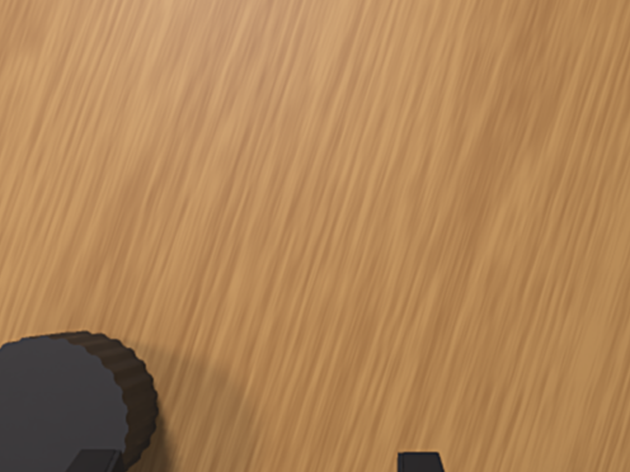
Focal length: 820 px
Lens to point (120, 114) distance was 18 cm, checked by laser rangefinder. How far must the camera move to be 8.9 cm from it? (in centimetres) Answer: That would be 9.1 cm.
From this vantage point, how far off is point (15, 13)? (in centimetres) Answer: 18.3 cm.
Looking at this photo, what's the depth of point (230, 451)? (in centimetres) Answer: The depth is 17.3 cm.
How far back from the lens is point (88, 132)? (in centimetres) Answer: The camera is 18 cm from point (88, 132).
